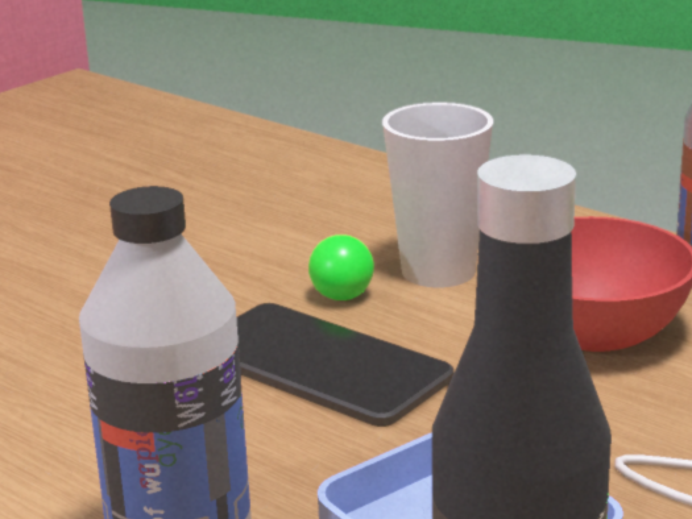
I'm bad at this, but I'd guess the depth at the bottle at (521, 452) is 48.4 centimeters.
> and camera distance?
44.7 centimeters
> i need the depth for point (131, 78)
406.6 centimeters
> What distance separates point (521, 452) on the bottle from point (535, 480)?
1 centimeter
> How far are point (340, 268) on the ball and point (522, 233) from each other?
42.6 centimeters
